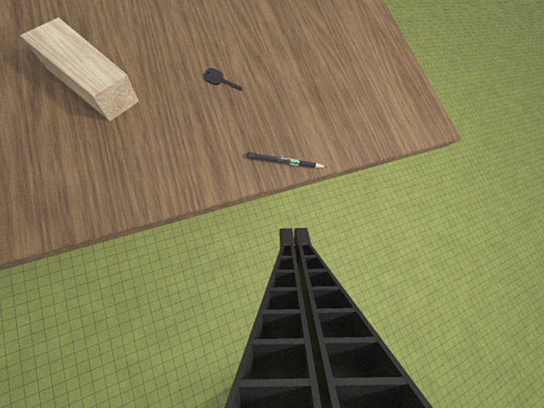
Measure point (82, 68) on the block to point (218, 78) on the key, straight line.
6.2 inches or so.
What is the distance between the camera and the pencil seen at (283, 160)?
About 12.5 inches.
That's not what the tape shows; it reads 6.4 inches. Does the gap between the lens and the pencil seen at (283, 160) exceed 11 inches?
Nope.
